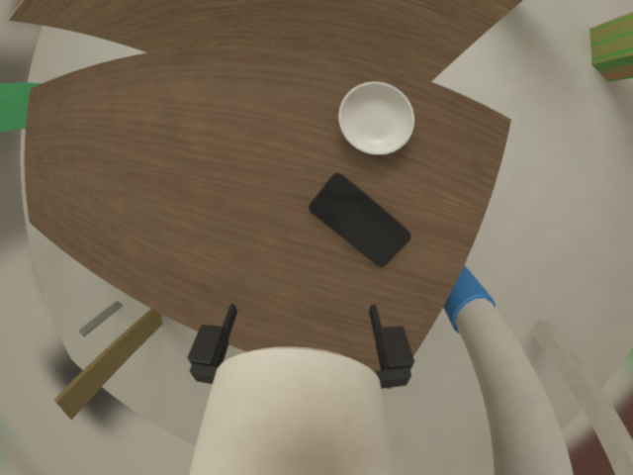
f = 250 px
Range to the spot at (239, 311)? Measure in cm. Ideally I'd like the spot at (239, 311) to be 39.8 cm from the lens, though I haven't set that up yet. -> 45.6 cm
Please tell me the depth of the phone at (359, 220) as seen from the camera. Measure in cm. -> 35.6 cm
